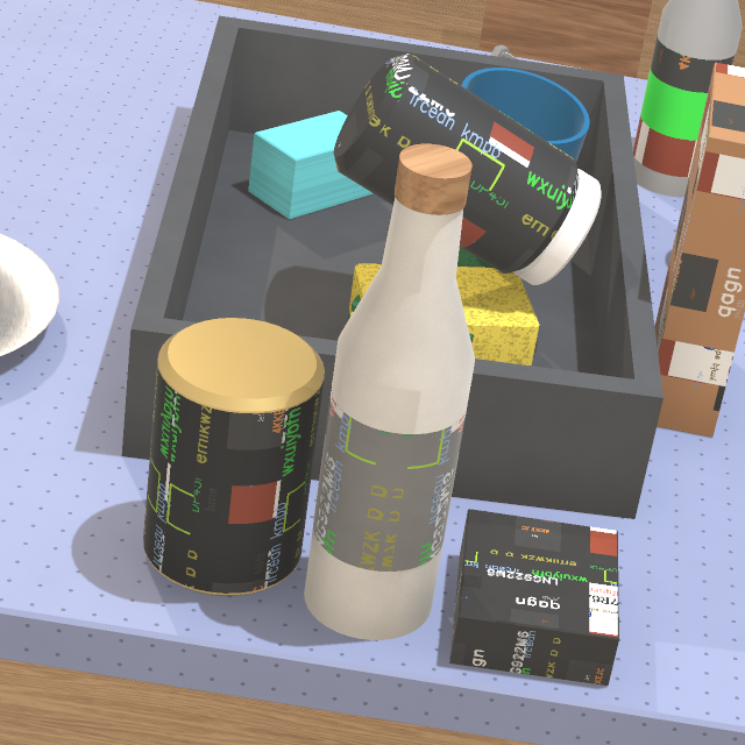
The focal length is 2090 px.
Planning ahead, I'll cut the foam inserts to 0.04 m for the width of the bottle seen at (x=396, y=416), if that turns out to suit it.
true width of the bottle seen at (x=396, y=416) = 0.06 m
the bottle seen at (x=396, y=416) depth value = 0.89 m
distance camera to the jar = 1.1 m
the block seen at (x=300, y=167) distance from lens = 1.25 m
